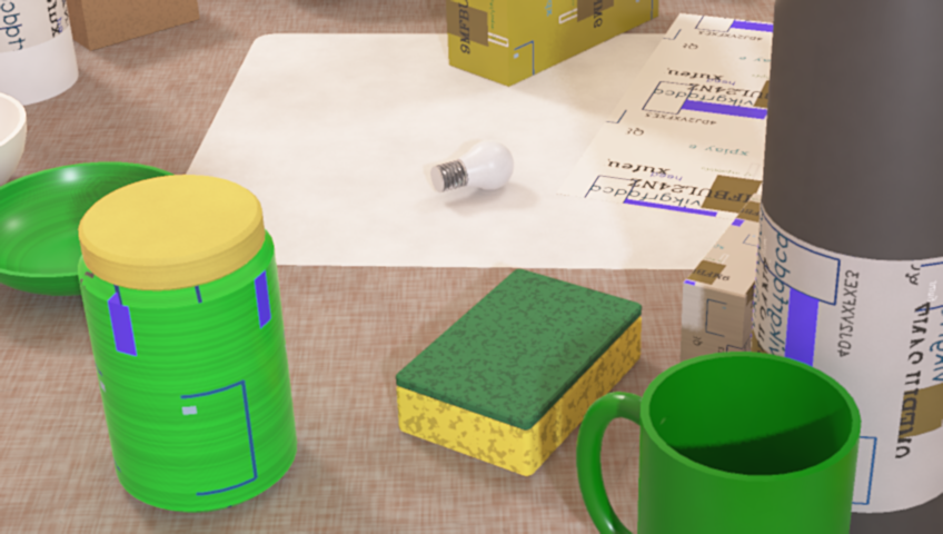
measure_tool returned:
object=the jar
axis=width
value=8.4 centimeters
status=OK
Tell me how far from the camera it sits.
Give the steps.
True size ≈ 8.4 cm (as stated)
Endpoints: (94, 361), (282, 325)
Size in the image = √((282 - 94)² + (361 - 325)²) = 191 px
Focal length ≈ 1560 px
Depth = focal length · true size / size in the image = 1560 · 8.4 / 191 = 68.6 cm
